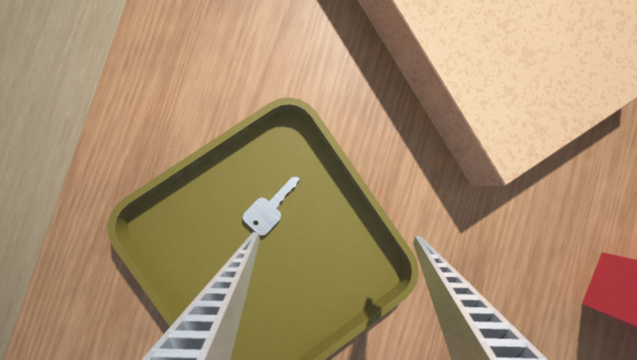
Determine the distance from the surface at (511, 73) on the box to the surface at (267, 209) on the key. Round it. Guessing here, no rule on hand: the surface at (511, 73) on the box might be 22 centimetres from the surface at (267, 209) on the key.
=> Measured in 3D, the distance from the surface at (511, 73) on the box to the surface at (267, 209) on the key is 18 centimetres.
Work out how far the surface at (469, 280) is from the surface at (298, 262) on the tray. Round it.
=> The surface at (298, 262) on the tray and the surface at (469, 280) are 13 centimetres apart.
